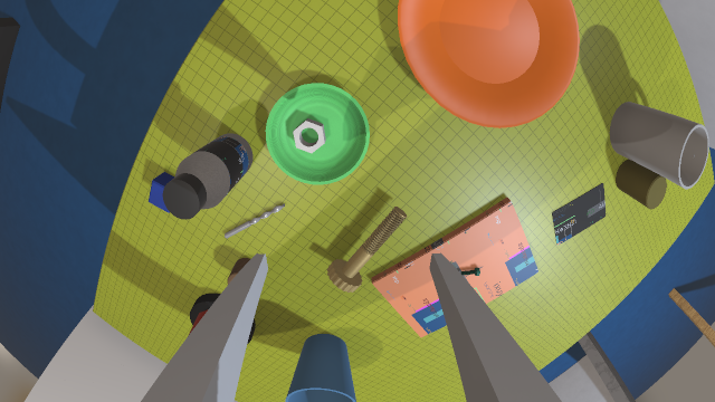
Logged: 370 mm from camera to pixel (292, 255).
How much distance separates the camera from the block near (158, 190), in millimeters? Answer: About 299 mm
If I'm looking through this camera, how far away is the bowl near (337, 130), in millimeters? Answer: About 304 mm
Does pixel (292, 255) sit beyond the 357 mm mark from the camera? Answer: Yes
